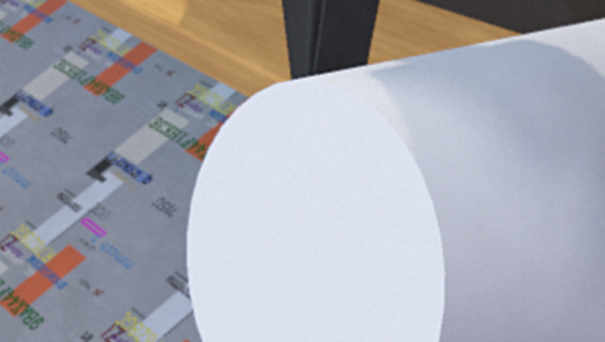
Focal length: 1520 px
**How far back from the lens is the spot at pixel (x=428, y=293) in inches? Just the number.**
8.3

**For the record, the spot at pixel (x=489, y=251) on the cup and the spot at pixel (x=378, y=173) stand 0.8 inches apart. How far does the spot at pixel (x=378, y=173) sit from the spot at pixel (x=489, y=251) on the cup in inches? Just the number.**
0.8

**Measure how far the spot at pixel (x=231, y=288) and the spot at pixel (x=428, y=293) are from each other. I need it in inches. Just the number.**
1.8

